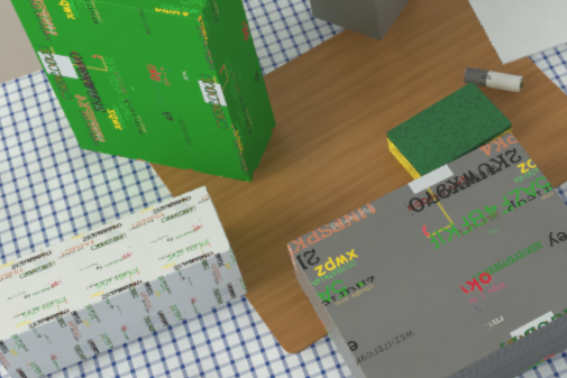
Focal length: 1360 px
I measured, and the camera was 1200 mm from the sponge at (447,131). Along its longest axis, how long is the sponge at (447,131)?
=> 100 mm
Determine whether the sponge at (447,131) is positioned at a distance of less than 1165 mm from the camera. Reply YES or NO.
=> NO
